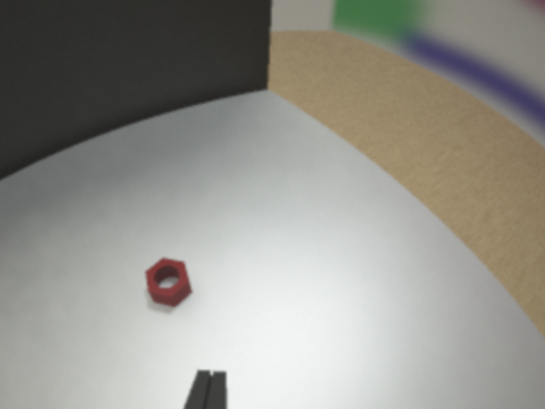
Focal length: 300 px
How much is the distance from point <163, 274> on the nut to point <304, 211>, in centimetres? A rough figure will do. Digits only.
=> 17
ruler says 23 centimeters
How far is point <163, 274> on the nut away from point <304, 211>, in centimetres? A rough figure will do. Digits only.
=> 23
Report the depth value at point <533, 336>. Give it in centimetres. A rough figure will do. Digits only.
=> 32
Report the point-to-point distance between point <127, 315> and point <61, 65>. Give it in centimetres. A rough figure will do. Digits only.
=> 54
